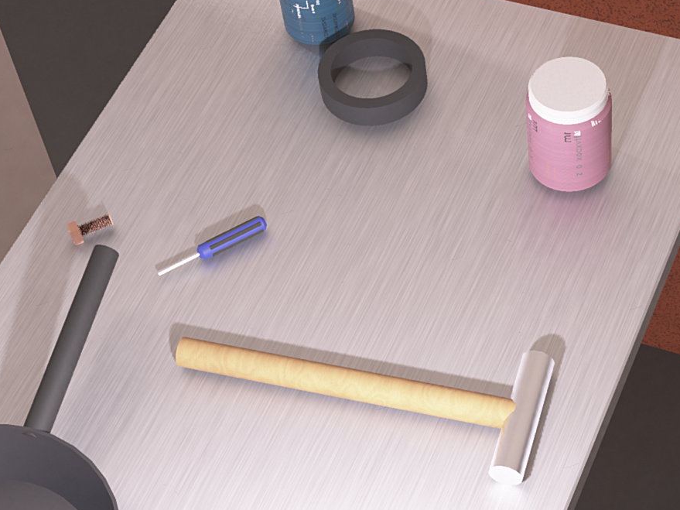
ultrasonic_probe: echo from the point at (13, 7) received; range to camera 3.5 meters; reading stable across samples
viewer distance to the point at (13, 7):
3.5 meters.
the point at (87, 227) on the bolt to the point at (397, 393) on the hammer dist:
0.39 meters.
